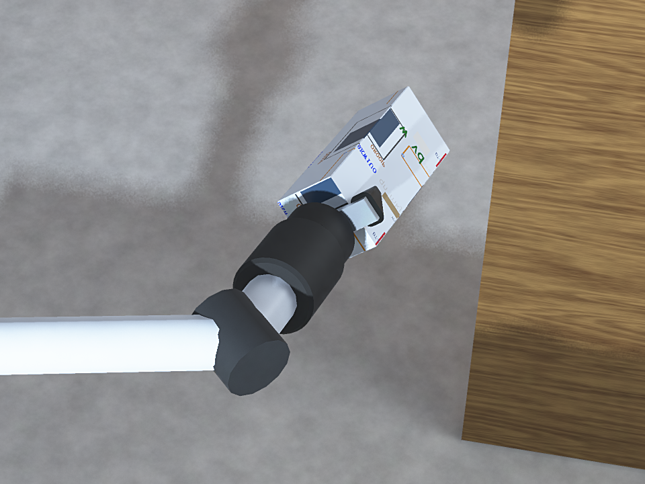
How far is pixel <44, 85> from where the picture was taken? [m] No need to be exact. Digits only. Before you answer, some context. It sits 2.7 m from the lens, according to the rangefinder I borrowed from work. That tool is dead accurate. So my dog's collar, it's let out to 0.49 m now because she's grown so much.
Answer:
2.7
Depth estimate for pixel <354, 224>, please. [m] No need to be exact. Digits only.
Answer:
1.3
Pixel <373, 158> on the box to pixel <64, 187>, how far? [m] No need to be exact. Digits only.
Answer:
1.3
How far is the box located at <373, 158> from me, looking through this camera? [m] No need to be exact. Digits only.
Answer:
1.3
